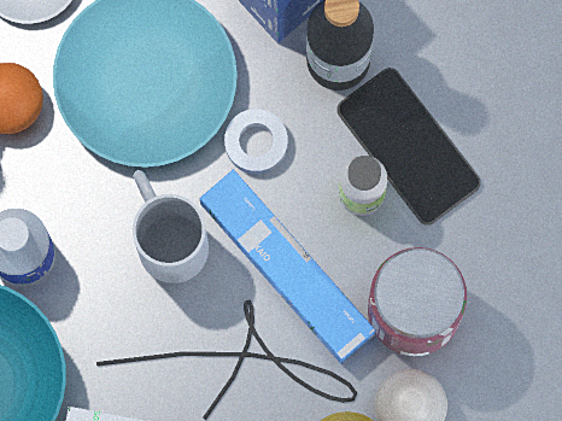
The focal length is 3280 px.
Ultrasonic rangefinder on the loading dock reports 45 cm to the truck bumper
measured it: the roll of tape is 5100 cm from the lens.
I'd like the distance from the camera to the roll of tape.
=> I think there's been a mix-up: it looks like 305 cm, not 5100 cm.
